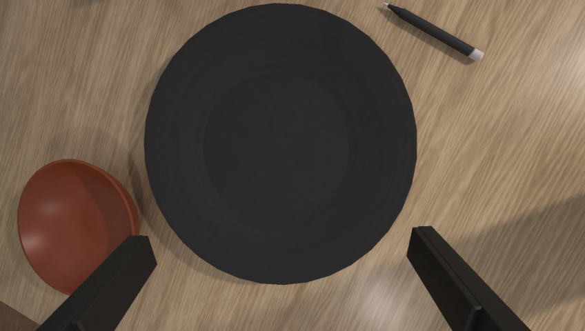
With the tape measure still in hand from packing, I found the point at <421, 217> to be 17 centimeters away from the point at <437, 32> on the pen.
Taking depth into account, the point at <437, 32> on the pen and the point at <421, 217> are 17 centimeters apart.
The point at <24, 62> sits 30 centimeters from the camera.
